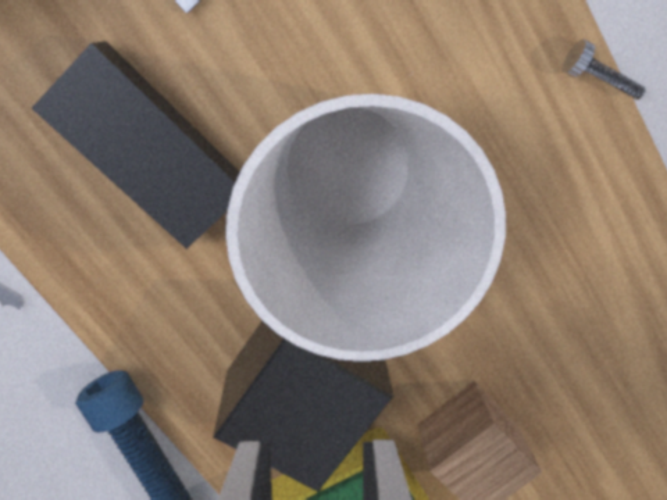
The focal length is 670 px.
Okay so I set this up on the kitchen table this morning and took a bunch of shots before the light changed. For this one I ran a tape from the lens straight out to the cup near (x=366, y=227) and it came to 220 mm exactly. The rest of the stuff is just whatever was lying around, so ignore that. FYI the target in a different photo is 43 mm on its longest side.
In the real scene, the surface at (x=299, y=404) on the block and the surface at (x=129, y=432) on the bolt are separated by 71 mm, point to point.
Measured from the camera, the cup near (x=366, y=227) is 220 mm away.
